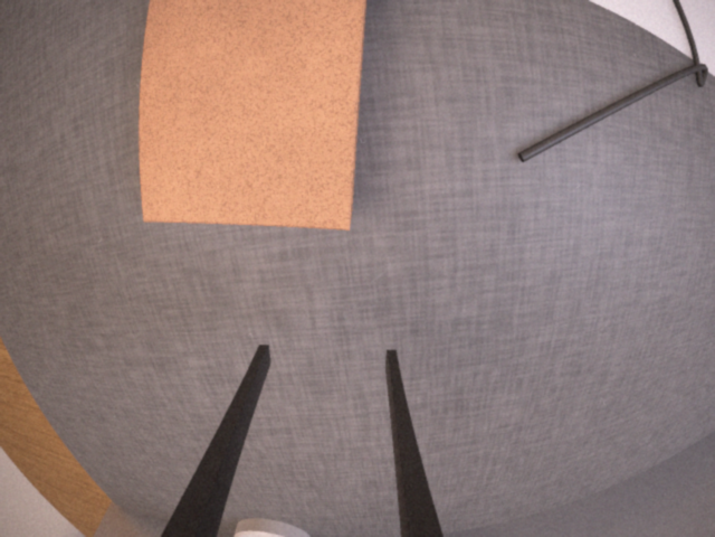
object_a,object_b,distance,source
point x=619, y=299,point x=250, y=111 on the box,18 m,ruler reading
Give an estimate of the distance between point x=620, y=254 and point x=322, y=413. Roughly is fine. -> Around 0.23 m
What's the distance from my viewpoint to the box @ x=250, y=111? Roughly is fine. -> Around 0.11 m
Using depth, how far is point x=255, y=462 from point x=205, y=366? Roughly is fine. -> Around 0.11 m
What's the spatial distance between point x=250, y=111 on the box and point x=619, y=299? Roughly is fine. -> About 0.25 m, going by the photo. Is 18 m a typo?
